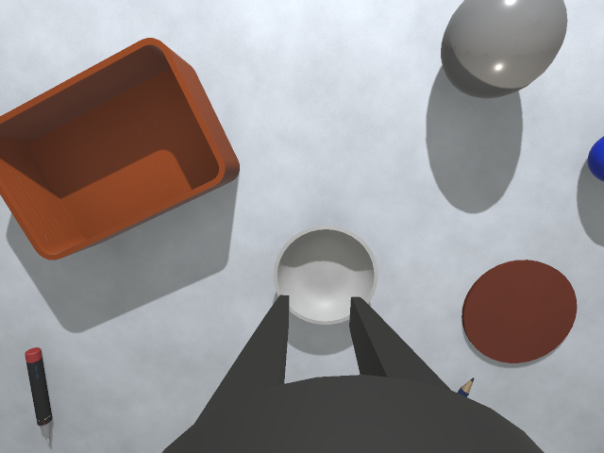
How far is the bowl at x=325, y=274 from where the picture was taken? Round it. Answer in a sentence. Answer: In camera coordinates, the bowl at x=325, y=274 has a depth of 26 cm.
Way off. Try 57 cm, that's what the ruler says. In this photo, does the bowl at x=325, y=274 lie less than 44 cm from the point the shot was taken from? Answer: no
